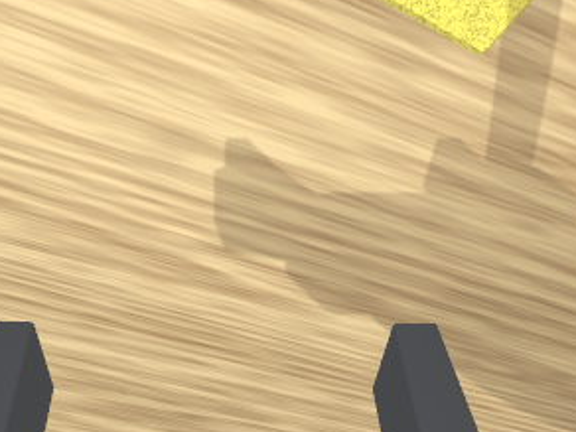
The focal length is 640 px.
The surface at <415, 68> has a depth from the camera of 22.7 centimetres.
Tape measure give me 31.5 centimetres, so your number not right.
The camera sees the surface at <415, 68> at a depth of 31.5 centimetres.
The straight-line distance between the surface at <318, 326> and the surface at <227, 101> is 18.5 centimetres.
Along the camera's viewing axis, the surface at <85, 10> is 27.8 centimetres out.
